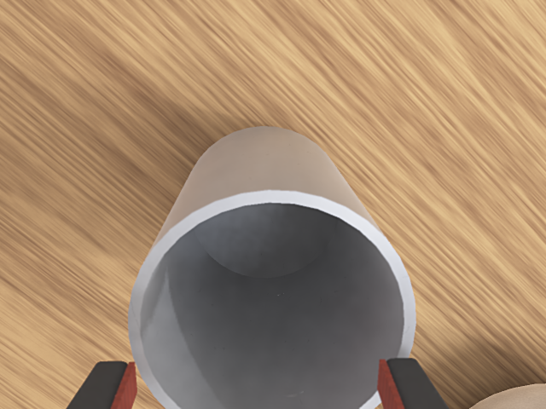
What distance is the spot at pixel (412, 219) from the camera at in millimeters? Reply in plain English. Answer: Seen from the camera, the spot at pixel (412, 219) lies at a depth of 244 mm.
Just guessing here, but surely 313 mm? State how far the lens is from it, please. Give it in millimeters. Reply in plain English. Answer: Relative to the camera, the spot at pixel (412, 219) sits at a depth of 244 mm.
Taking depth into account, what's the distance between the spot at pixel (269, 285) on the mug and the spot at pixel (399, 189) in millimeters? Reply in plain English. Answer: Going straight from the spot at pixel (269, 285) on the mug to the spot at pixel (399, 189) covers 73 mm.
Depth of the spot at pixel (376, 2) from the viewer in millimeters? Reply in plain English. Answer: The camera is separated from the spot at pixel (376, 2) by 217 mm.
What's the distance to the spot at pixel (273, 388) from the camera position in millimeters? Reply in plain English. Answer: The camera is separated from the spot at pixel (273, 388) by 165 mm.
